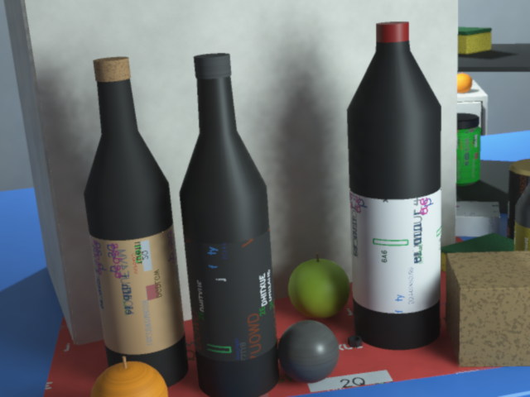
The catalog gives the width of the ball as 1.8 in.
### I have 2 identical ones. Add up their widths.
Going by the figure you gave, it's 3.6 in.

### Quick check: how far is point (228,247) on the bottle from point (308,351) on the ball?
I get 4.1 in.

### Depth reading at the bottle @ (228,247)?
20.9 in from the camera.

